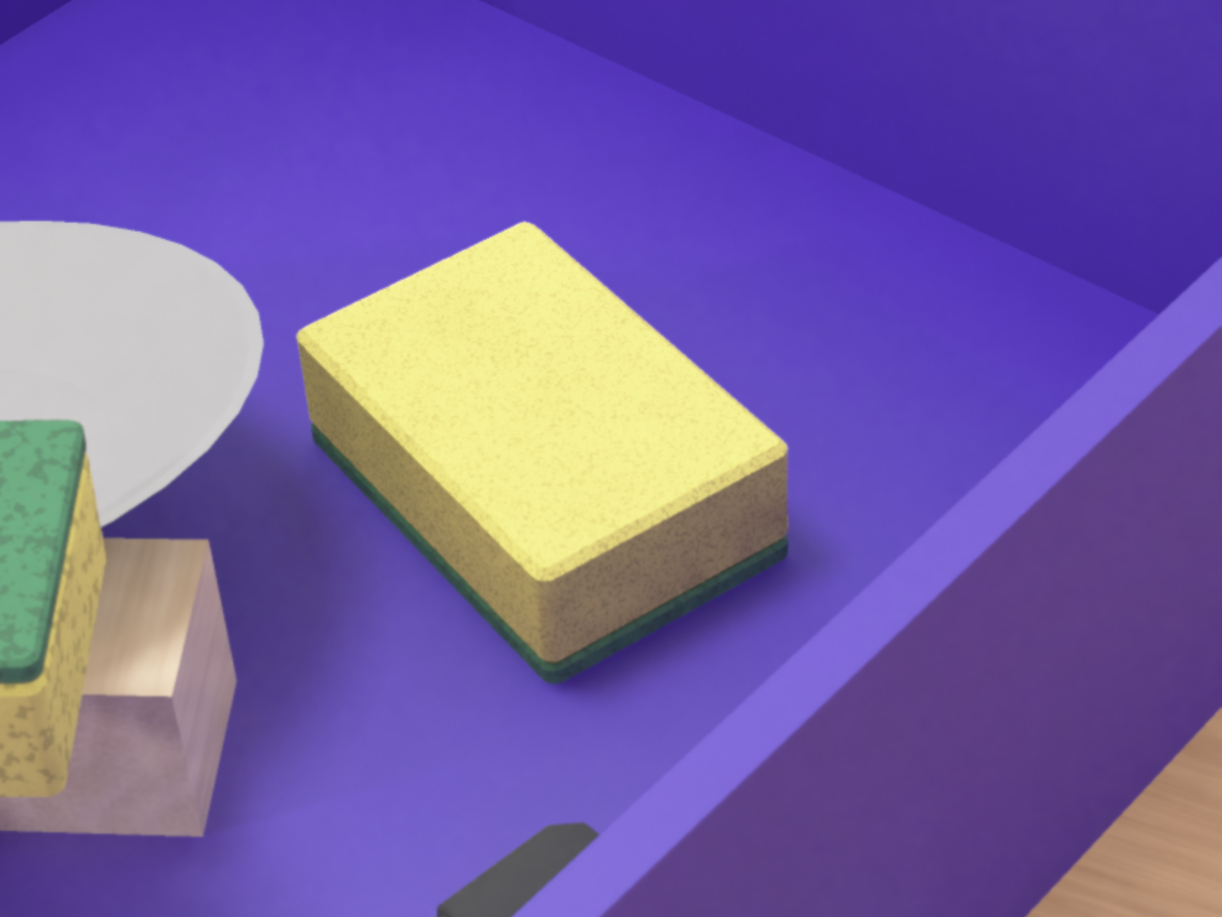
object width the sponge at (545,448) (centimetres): 7
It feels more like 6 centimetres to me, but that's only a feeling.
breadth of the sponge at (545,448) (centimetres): 7
